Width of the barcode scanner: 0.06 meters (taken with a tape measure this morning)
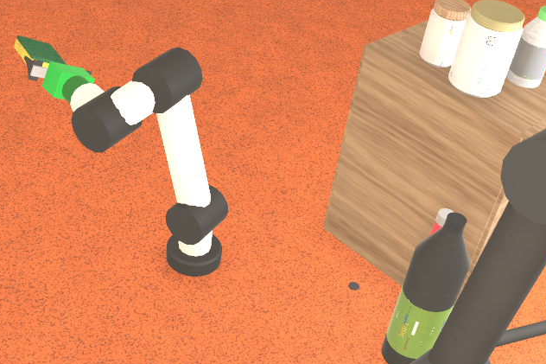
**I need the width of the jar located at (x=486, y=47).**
Roughly 0.08 meters

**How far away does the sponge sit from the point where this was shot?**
Roughly 1.39 meters

